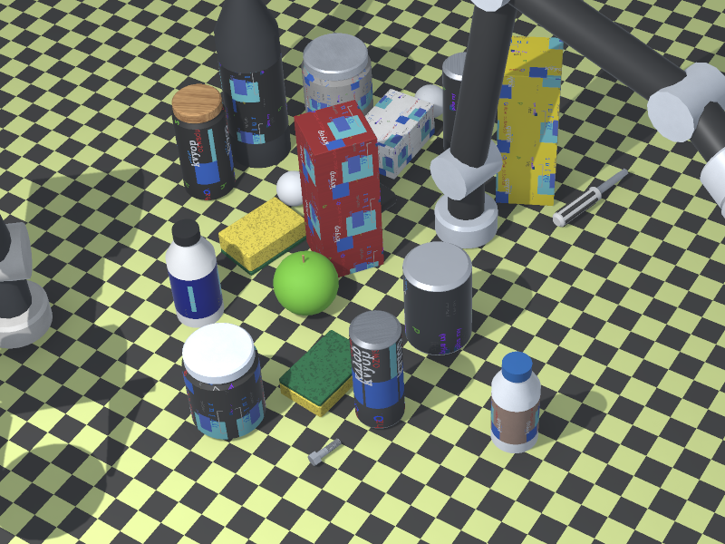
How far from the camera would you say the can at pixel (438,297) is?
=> I'd say 5.3 feet.
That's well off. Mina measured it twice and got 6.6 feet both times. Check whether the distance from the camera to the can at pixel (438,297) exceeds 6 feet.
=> yes
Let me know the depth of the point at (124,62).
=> That's 8.5 feet.
